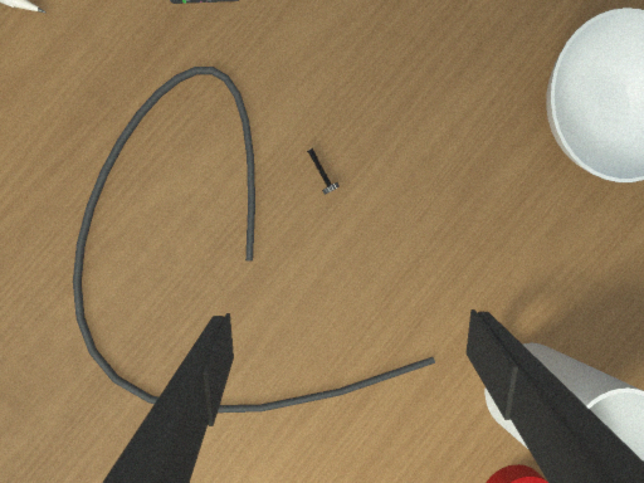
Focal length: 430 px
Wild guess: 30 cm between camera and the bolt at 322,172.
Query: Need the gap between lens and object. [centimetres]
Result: 34.7 centimetres
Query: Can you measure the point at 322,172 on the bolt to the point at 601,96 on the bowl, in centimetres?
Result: 26.3 centimetres
